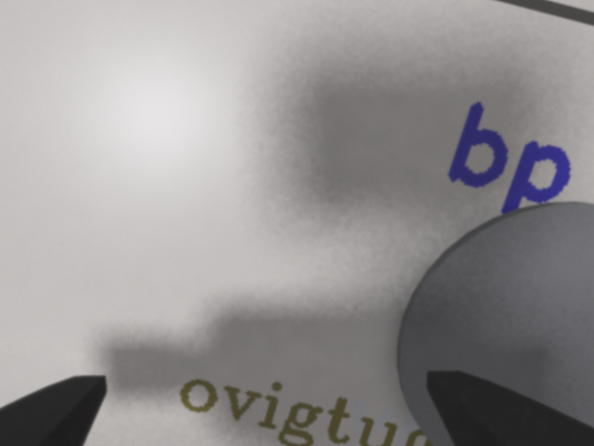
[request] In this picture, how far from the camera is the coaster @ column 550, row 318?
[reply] 130 mm.
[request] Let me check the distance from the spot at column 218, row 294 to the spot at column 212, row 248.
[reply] 14 mm.
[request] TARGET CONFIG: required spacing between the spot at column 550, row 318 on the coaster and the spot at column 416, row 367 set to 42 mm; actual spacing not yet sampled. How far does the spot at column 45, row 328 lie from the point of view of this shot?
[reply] 124 mm.
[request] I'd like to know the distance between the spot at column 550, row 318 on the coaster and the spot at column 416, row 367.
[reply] 39 mm.
